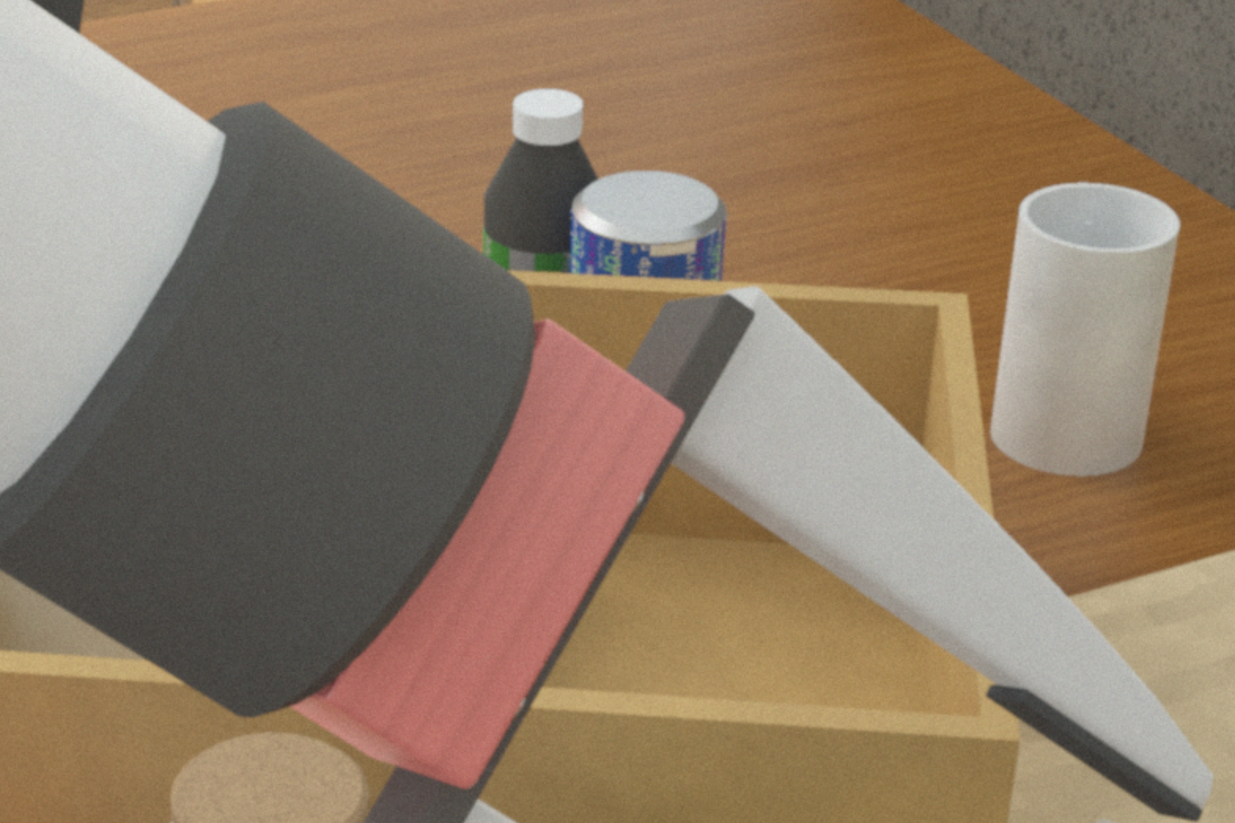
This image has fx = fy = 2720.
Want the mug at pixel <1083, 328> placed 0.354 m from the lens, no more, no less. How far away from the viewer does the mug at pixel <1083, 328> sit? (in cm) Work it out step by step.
Real span ≈ 6.5 cm
Endpoints: (1006, 318), (1158, 340)
Span in pixels = √((1158 - 1006)² + (340 - 318)²) = 154 px
Distance from the camera = focal length × real span / span in pixels = 2720 × 6.5 / 154 = 114.8 cm
